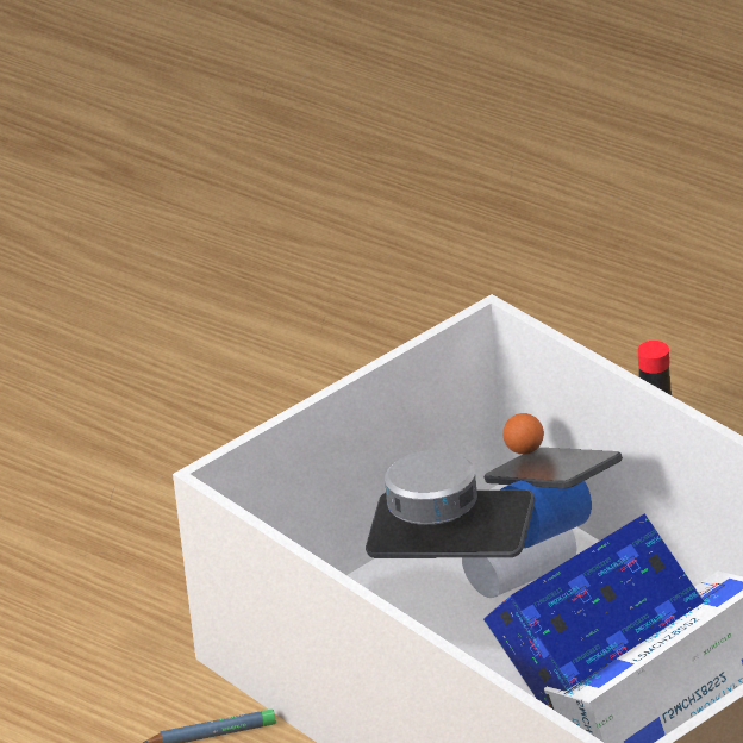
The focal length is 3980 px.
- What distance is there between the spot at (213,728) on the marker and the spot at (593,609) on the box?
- About 0.42 meters.
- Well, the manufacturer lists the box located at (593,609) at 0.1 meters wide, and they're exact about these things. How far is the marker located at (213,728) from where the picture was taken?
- About 3.88 meters.
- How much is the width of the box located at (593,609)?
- 0.1 meters.
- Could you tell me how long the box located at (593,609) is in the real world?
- About 0.18 meters.
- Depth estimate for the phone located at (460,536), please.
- About 3.91 meters.
